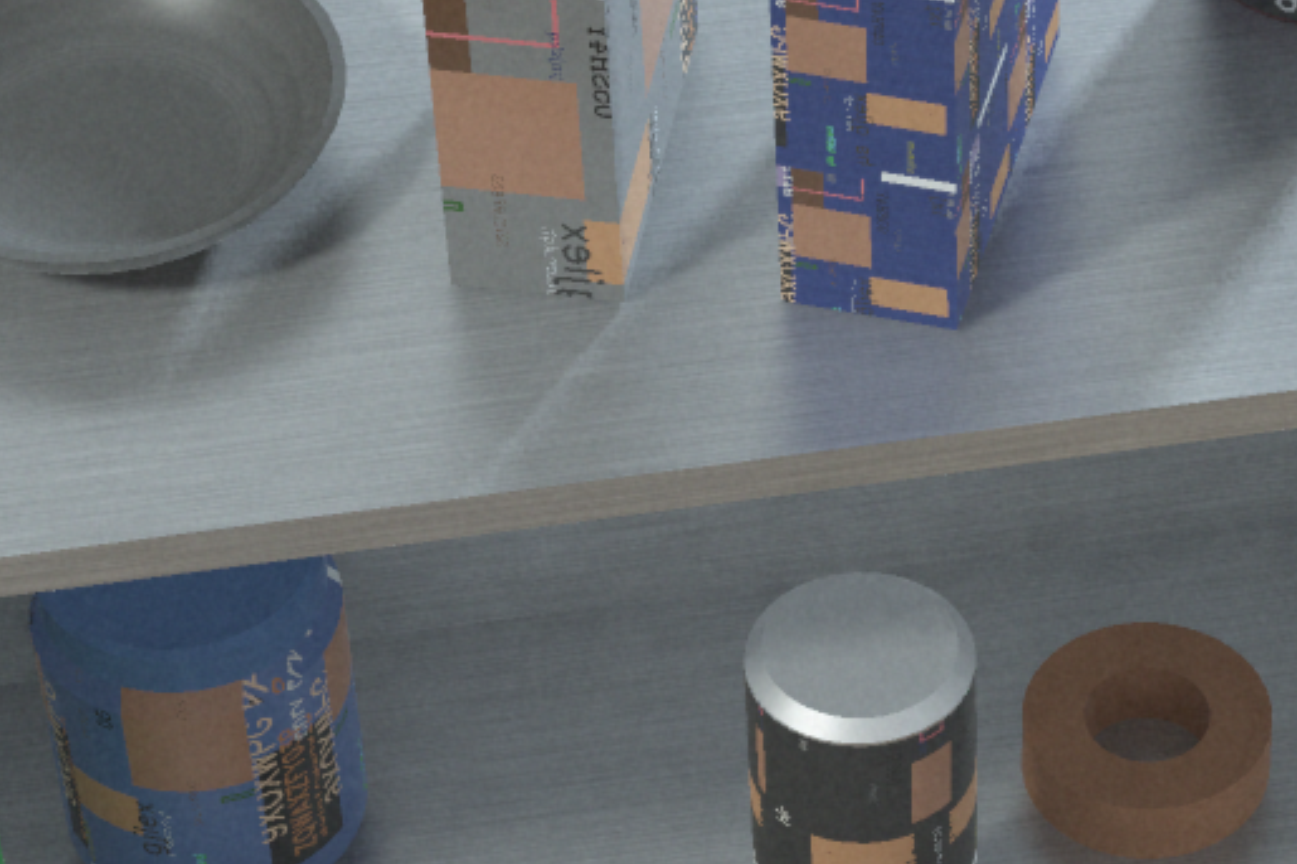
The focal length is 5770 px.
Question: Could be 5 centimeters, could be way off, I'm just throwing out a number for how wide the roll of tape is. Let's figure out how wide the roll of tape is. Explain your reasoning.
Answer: Depth ≈ 145.0 cm
Opposite edges: (1023, 740), (1270, 740)
Span in pixels = 1270 - 1023 = 247 px
True span = depth * span in pixels / focal length = 145.0 * 247 / 5770 = 6.2 cm
